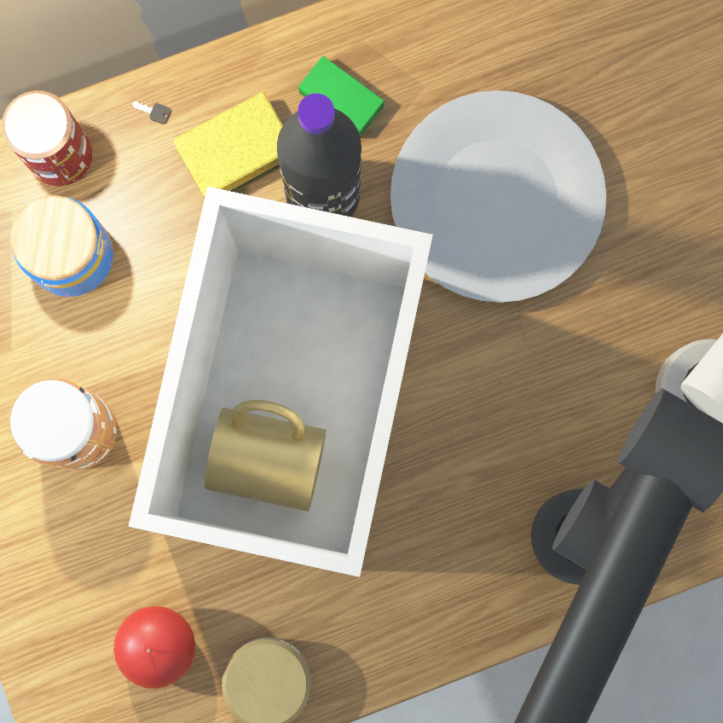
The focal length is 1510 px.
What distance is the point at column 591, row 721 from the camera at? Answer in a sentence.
Along the camera's viewing axis, the point at column 591, row 721 is 209 cm out.

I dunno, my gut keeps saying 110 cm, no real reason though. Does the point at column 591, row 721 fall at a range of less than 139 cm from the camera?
no

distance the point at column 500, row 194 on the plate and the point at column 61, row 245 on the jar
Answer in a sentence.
In the real scene, the point at column 500, row 194 on the plate and the point at column 61, row 245 on the jar are separated by 44 cm, point to point.

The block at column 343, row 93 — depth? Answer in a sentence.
The depth at the block at column 343, row 93 is 152 cm.

